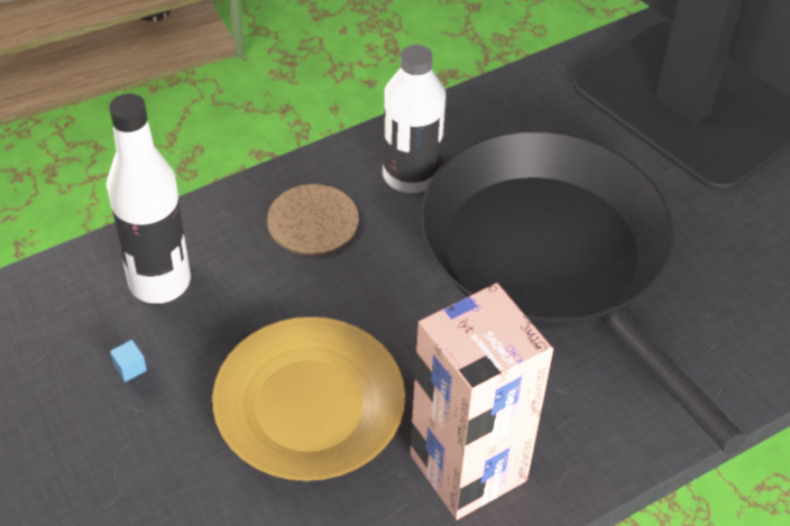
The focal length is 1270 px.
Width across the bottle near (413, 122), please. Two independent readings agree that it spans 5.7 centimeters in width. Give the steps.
Physical size = 5.7 cm (from the question)
So the width is 5.7 cm.
